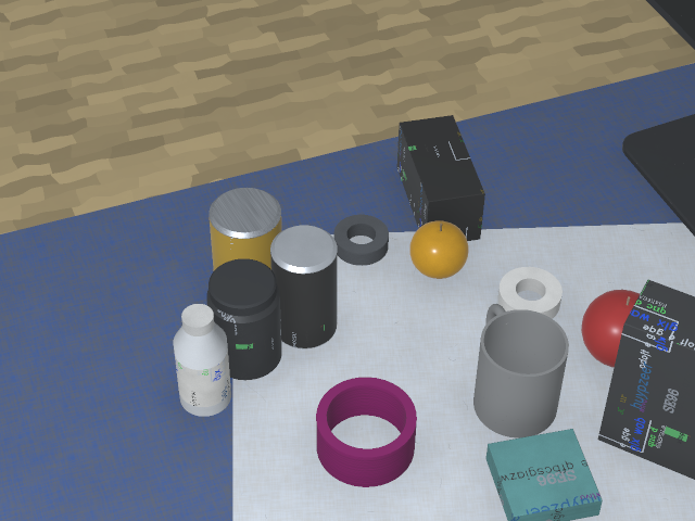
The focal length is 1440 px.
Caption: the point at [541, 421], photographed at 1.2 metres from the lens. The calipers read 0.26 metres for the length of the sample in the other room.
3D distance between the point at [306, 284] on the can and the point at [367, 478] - 0.17 metres
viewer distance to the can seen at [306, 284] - 1.21 metres
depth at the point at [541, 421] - 1.2 metres
